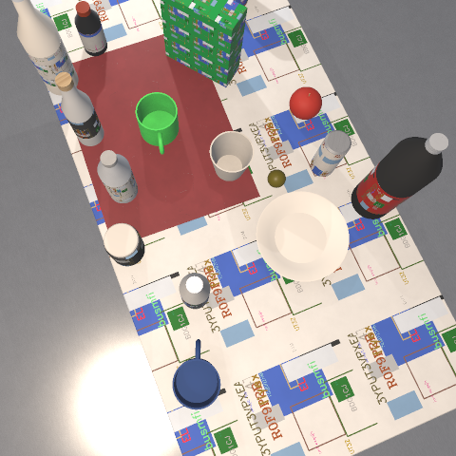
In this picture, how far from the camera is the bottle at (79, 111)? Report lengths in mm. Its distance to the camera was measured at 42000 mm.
Roughly 952 mm. The 42000 mm figure must have the wrong number or unit.
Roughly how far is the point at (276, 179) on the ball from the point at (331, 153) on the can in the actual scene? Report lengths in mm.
131 mm
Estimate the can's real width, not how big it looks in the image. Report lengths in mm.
50 mm
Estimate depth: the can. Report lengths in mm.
958 mm
